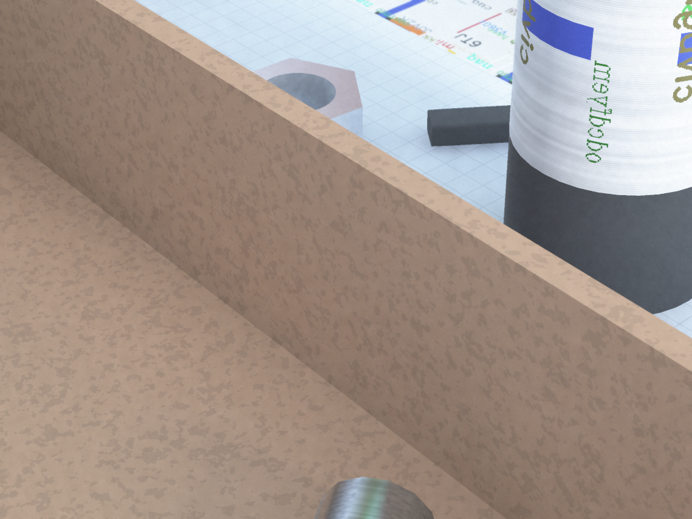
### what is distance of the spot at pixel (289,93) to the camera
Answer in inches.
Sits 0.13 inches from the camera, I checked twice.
0.13 inches can't be right. It looks like about 19.8 inches.

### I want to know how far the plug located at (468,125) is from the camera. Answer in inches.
Roughly 19.6 inches from the viewpoint.

